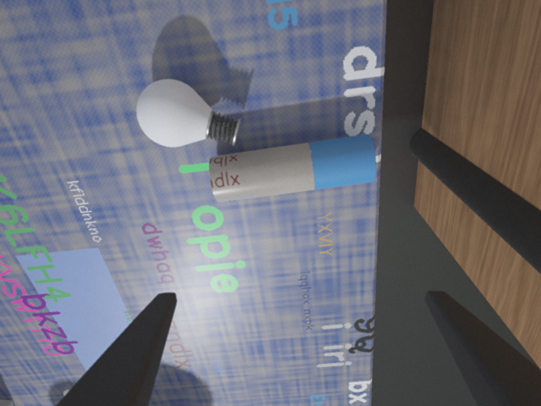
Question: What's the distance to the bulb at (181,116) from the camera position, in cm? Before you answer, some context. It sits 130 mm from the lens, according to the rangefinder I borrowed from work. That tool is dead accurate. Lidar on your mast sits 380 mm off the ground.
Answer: 13 cm

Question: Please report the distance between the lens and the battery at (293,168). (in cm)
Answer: ~14.5 cm

